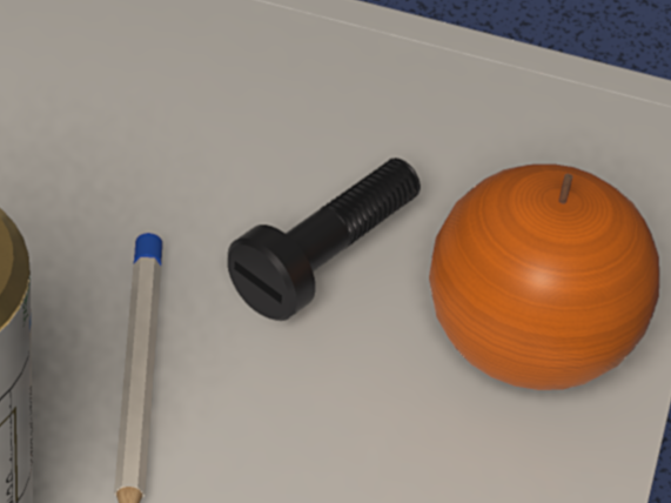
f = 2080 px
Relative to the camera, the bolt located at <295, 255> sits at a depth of 26in.
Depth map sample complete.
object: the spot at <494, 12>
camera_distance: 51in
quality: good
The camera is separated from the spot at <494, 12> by 51in.
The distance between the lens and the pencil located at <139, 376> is 25in.
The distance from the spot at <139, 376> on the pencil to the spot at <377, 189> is 4in.
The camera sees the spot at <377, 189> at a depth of 27in.
